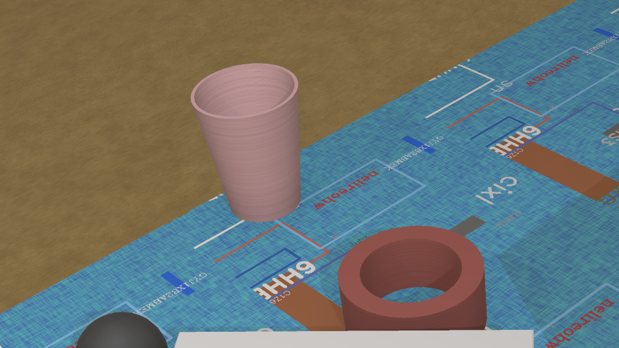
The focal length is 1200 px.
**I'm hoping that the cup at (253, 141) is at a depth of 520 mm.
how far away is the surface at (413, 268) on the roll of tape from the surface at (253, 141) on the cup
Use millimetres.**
169

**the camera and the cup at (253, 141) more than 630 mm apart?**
Yes.

